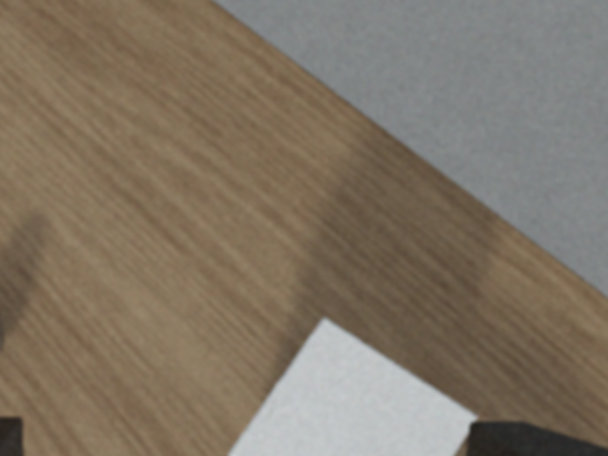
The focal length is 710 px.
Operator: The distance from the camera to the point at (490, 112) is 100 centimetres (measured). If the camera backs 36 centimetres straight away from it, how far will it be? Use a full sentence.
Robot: It works out to 136 centimetres.
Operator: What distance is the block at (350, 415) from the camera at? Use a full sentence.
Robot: The block at (350, 415) has a depth from the camera of 15.4 centimetres.
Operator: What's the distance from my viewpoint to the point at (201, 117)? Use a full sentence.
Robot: The camera is separated from the point at (201, 117) by 22.3 centimetres.
